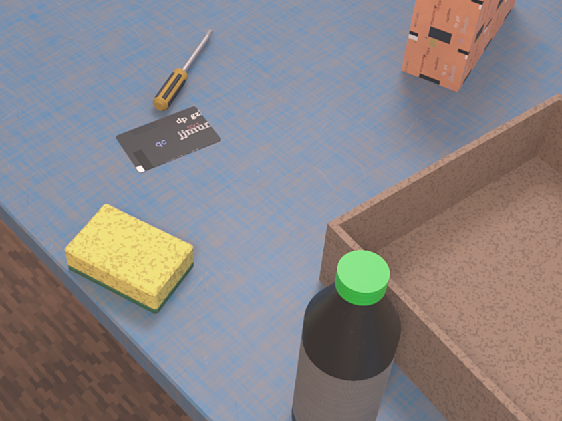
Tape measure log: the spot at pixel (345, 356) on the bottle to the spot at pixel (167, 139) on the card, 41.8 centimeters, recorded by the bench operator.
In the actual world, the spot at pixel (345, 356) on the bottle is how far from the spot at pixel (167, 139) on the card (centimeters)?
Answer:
41.8 centimeters
